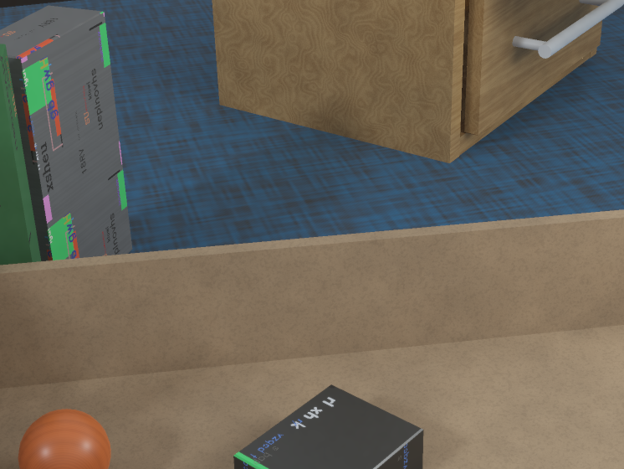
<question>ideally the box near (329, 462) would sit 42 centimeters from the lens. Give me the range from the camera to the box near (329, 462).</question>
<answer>roughly 52.2 centimeters</answer>
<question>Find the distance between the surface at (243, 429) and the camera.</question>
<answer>roughly 58.6 centimeters</answer>
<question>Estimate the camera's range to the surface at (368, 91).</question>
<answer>roughly 88.4 centimeters</answer>
